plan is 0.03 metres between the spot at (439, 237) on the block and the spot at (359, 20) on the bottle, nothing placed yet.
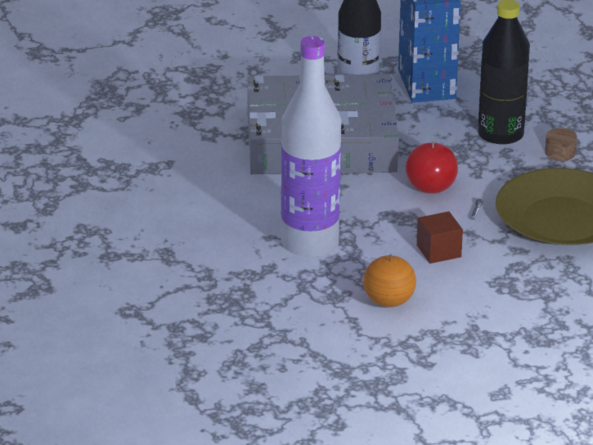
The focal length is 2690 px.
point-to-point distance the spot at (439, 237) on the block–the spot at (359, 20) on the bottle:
0.4 metres
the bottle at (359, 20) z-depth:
3.73 metres
